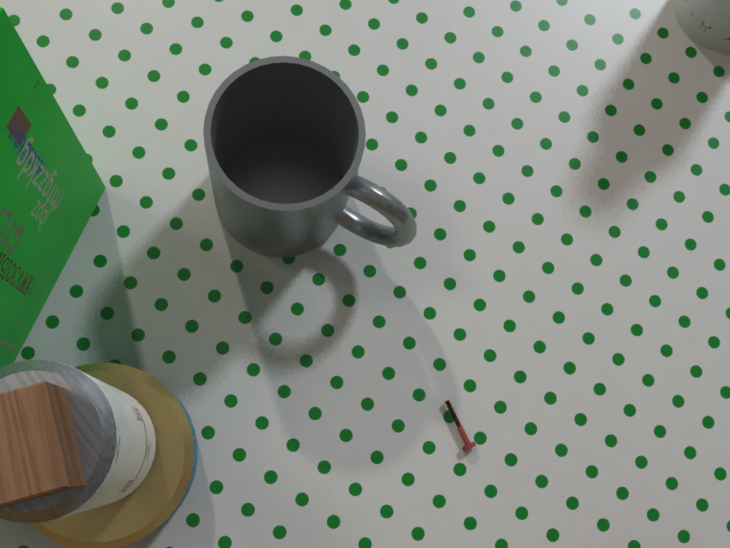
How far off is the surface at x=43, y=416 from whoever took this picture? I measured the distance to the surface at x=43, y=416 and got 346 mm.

346 mm

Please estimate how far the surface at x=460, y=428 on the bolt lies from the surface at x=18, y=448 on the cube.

307 mm

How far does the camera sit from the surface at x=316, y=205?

495 mm

